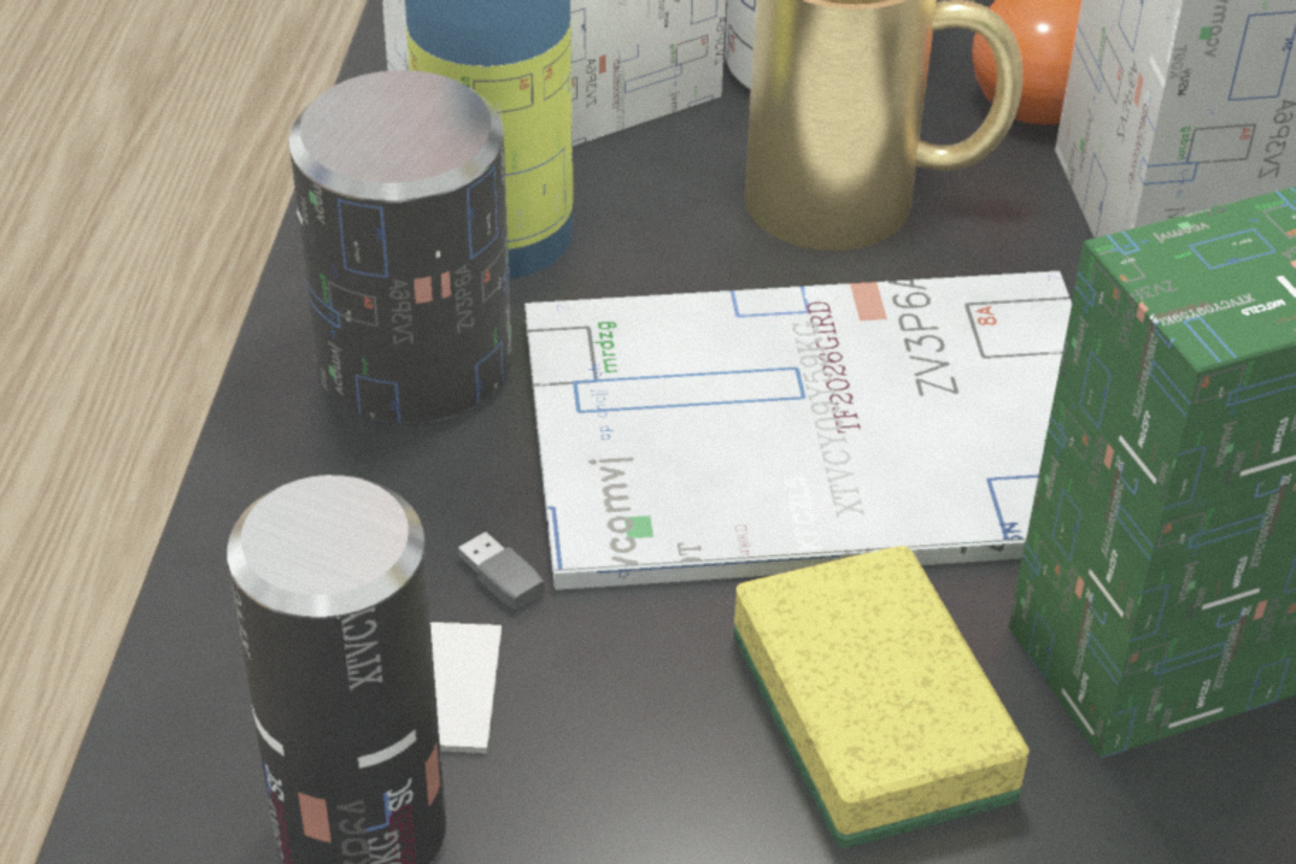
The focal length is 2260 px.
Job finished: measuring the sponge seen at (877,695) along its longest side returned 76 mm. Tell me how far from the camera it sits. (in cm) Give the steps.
Real size = 7.6 cm (given)
Endpoints: (817, 565), (944, 820)
Size in the image = √((944 - 817)² + (820 - 565)²) = 285 px
Depth = focal length · real size / size in the image = 2260 · 7.6 / 285 = 60.3 cm
